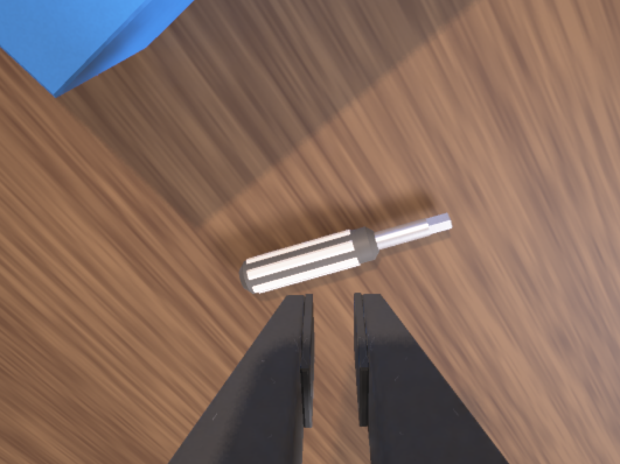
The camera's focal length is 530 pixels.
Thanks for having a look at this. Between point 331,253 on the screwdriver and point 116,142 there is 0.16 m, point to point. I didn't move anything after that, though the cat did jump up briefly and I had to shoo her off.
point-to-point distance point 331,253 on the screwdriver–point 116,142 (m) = 0.16
